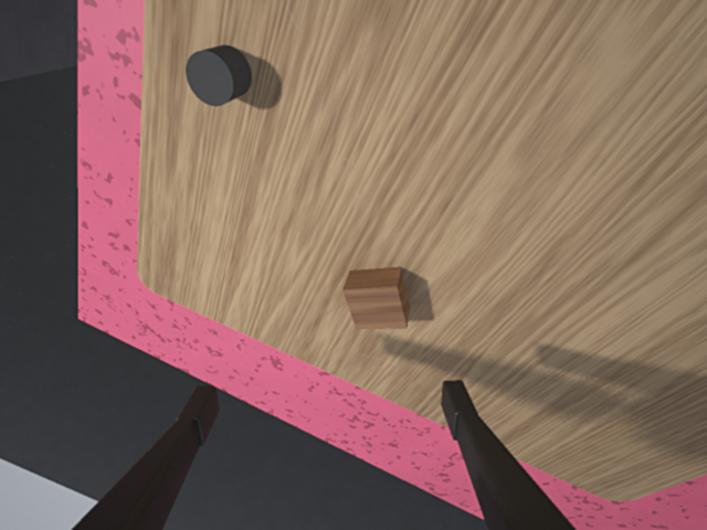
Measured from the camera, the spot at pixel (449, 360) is 0.25 metres away.
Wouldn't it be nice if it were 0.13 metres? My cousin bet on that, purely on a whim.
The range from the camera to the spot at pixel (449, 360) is 0.25 metres.
